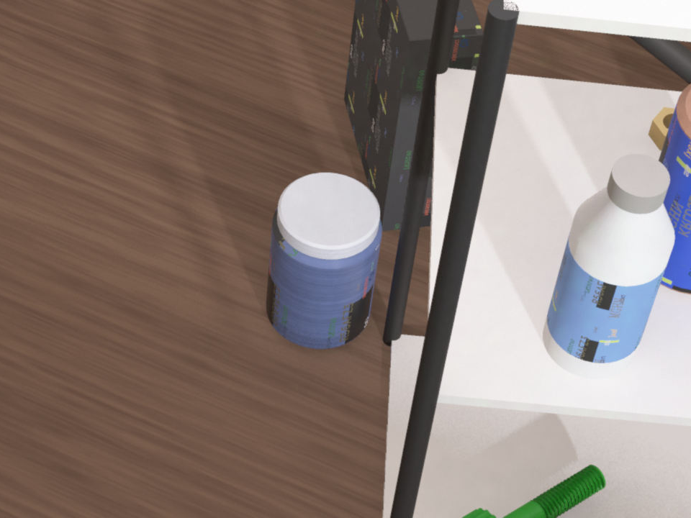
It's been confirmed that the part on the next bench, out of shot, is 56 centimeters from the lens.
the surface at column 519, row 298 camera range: 102.3 centimeters
